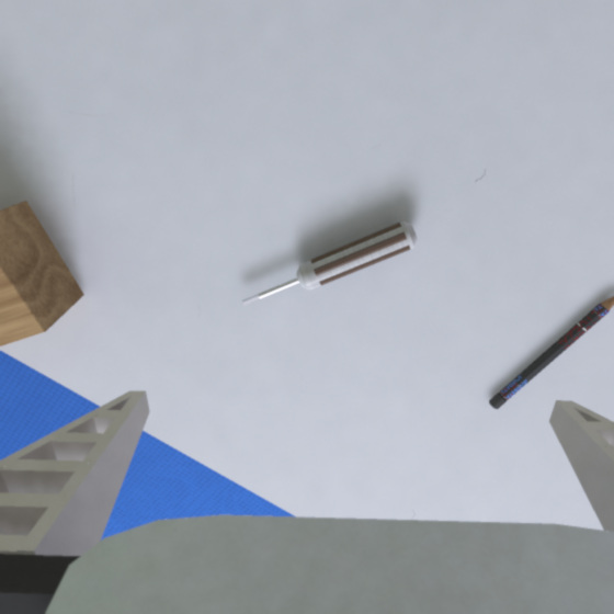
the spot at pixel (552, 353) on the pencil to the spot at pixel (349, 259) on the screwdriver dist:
135 millimeters
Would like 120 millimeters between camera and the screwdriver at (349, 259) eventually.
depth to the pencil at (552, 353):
265 millimeters
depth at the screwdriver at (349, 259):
231 millimeters
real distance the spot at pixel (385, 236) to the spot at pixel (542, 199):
82 millimeters
